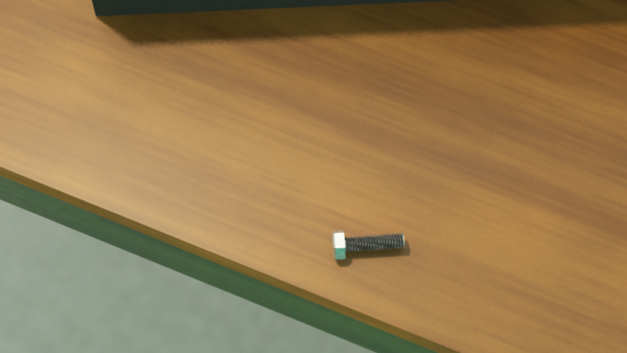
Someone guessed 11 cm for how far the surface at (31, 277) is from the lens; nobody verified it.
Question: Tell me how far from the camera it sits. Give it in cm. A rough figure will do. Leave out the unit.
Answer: 115

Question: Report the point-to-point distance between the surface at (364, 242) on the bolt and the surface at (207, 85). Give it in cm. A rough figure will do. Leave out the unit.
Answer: 7

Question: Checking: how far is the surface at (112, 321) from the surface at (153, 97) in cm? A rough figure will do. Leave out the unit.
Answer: 62

